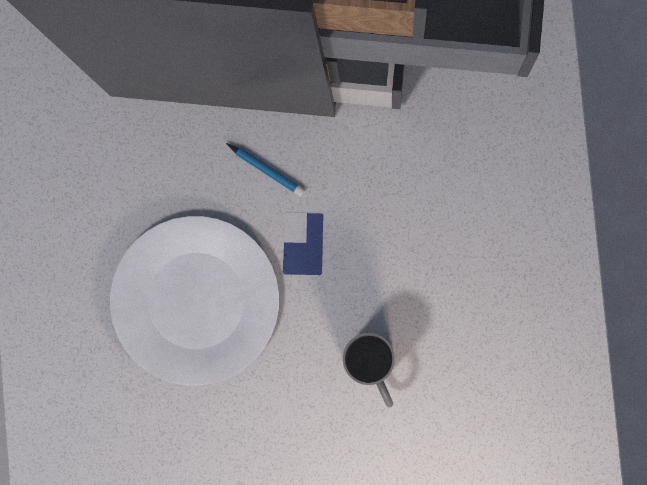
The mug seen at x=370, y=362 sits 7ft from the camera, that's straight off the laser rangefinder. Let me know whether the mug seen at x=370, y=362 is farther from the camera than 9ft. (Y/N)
N.
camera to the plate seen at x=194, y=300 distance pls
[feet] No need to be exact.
7ft.
